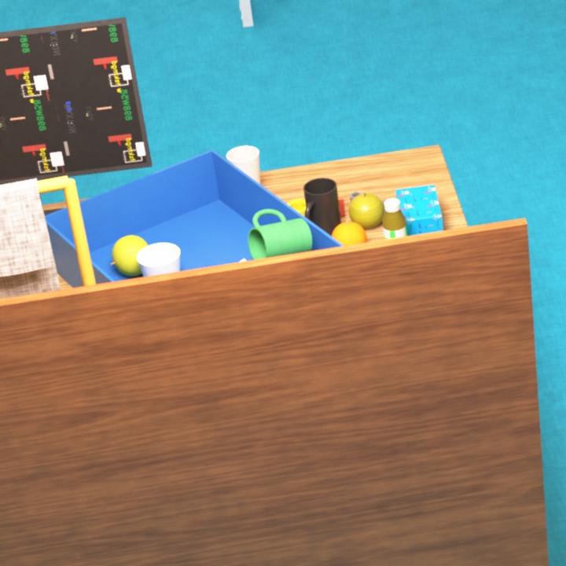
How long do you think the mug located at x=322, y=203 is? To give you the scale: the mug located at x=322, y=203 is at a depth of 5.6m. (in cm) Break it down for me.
Distance = 560.0 cm (your figure)
Opposite edges: (321, 177), (323, 229)
Size in the image = √((323 - 321)² + (229 - 177)²) = 52 px
Focal length ≈ 1990 px
True size = distance × size in the image / focal length = 560.0 × 52 / 1990 = 14.6 cm
